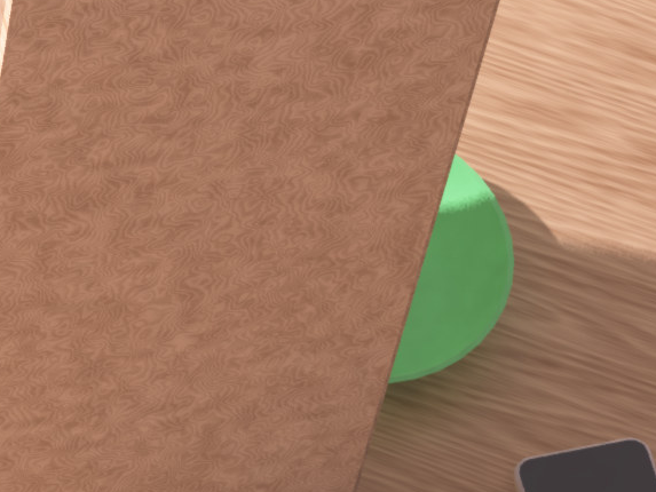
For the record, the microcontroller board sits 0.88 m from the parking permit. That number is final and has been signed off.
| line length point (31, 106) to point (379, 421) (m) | 0.66 |
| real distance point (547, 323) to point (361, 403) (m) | 0.38 |
